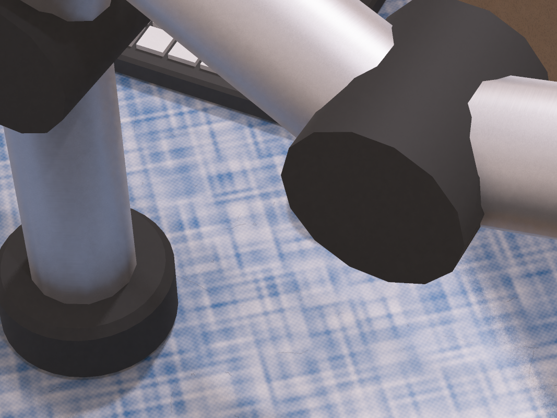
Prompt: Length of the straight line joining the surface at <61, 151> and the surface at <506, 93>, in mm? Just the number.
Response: 228

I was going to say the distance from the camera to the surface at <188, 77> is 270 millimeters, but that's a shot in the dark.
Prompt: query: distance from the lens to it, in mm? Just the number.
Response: 893

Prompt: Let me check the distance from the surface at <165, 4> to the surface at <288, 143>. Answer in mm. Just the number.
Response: 317

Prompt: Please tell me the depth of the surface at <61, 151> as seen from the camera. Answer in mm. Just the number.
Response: 691

